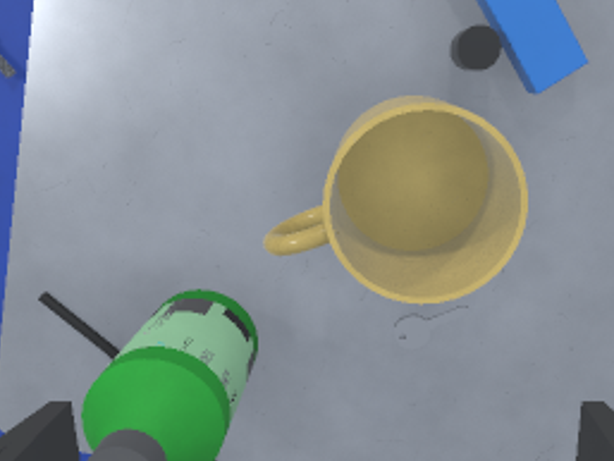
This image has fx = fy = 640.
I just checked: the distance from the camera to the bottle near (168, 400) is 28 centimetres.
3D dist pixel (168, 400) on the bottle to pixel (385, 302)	14 centimetres
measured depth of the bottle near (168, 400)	28 centimetres
